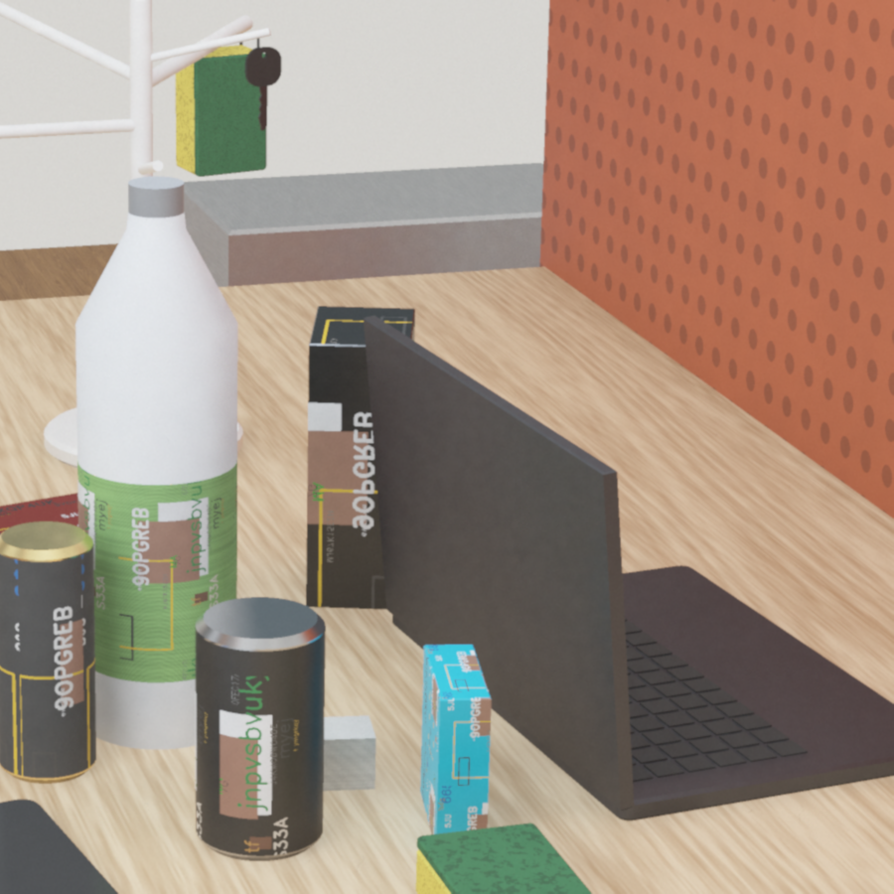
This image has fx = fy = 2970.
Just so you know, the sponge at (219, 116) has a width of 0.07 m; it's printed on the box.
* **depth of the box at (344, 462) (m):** 2.11
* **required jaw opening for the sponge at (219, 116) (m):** 0.07
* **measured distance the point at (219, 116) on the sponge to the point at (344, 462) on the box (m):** 0.5
